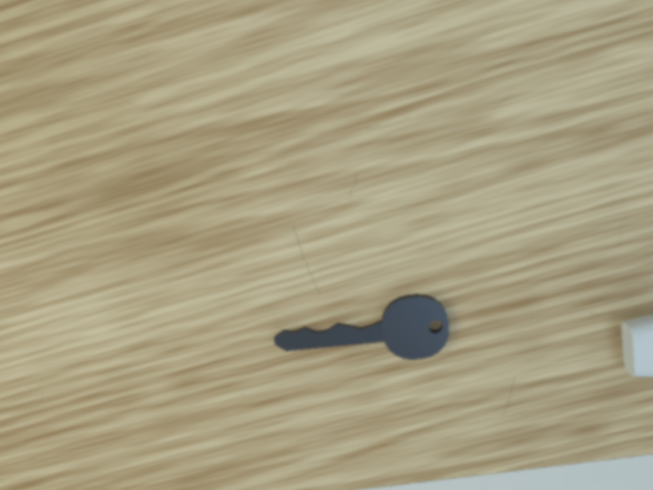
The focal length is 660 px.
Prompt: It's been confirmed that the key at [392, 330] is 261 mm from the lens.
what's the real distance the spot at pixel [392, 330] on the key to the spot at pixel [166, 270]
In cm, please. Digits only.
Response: 9.2

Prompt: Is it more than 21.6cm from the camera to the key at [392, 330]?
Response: Yes.

